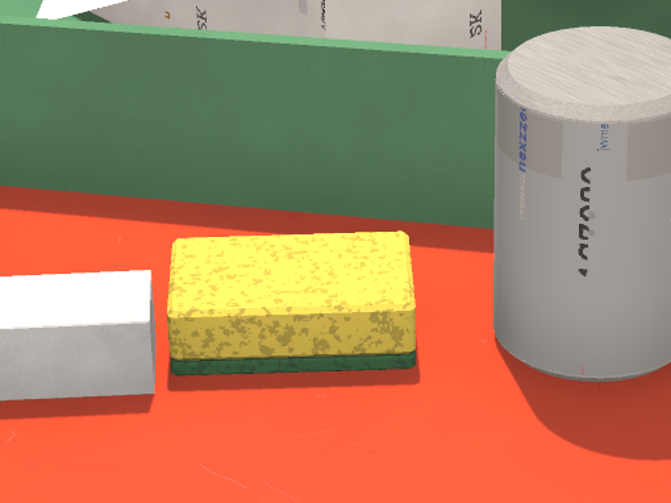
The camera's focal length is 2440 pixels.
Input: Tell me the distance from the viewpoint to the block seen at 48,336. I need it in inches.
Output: about 34.3 in
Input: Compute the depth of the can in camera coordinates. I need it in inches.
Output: about 33 in
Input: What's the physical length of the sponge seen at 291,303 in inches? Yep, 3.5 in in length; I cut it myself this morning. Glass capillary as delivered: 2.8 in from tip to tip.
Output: 3.5 in
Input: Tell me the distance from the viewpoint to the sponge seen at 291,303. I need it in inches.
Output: about 34.5 in
